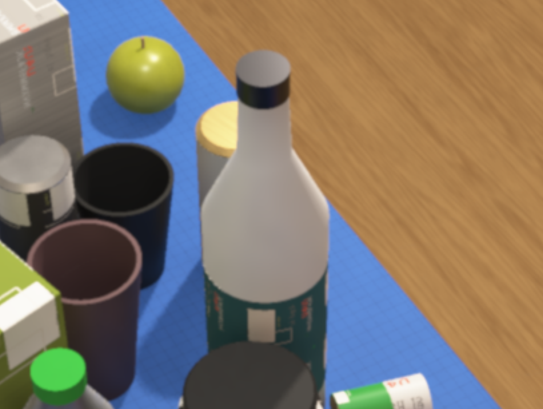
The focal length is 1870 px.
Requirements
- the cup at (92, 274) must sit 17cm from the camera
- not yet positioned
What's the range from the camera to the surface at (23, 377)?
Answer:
109cm
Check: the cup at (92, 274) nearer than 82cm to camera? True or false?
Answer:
false
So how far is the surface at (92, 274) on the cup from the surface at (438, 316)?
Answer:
125.2cm
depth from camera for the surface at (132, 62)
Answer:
140.1cm
